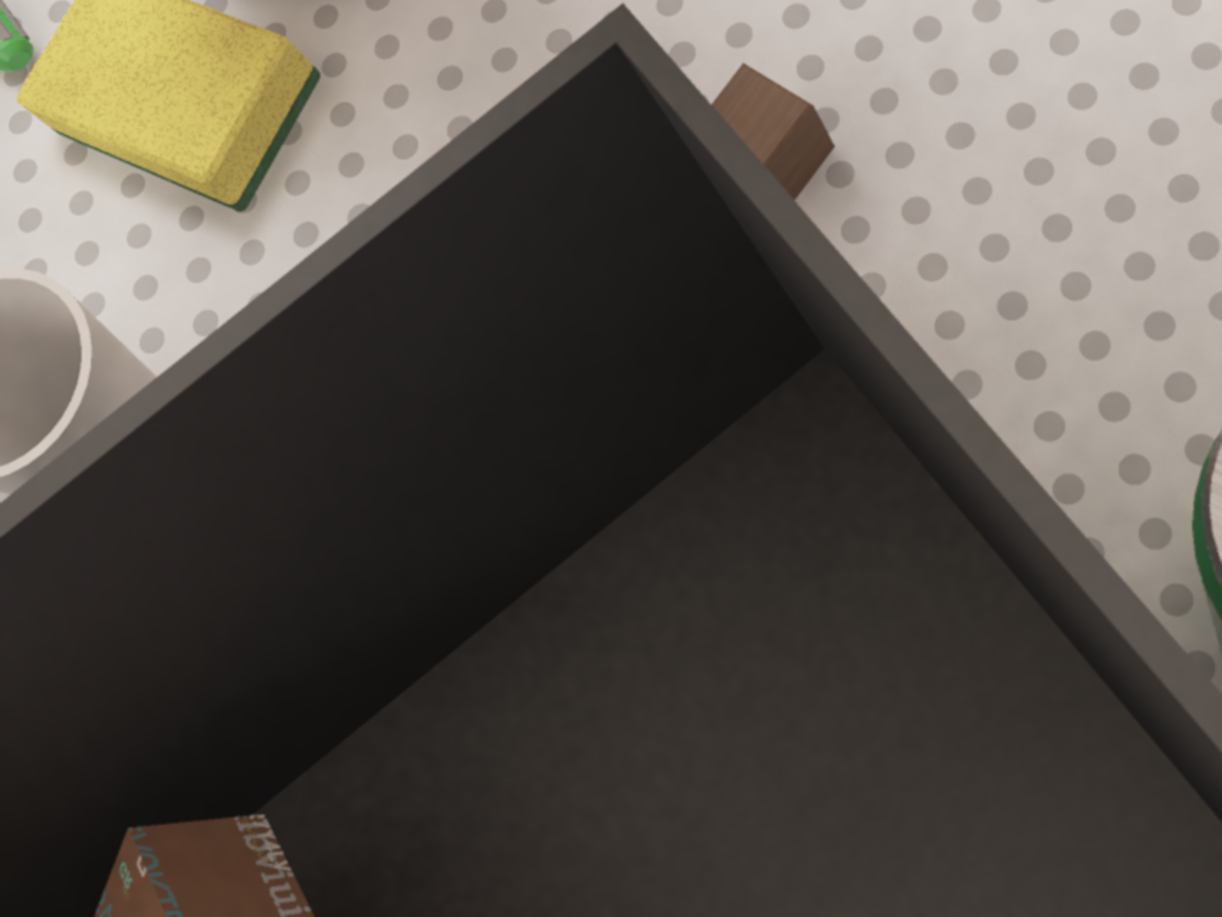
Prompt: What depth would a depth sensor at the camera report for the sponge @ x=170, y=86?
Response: Roughly 75.1 cm from the viewpoint.

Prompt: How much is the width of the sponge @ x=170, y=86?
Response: 5.9 cm

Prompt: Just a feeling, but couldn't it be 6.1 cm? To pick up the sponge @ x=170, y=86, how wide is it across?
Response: 5.9 cm, roughly.

